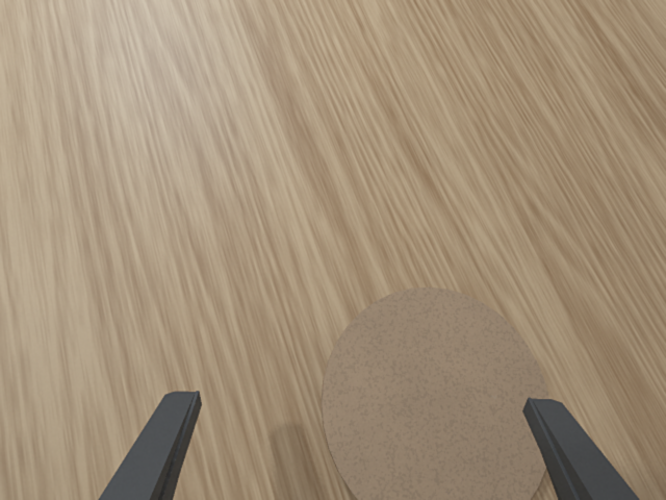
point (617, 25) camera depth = 24.3 cm
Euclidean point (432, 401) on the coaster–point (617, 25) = 24.4 cm
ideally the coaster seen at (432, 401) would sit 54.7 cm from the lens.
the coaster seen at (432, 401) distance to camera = 15 cm
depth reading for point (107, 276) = 15.3 cm
